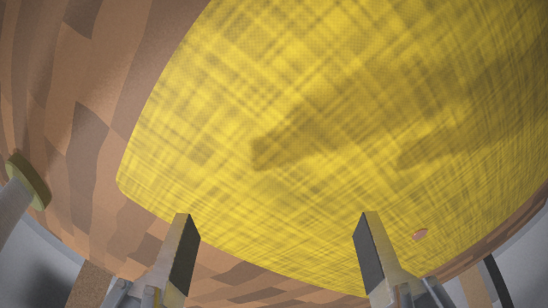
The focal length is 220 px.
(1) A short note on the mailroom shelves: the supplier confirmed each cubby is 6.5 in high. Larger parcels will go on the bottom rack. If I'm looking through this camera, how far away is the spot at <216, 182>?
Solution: approx. 5.7 in
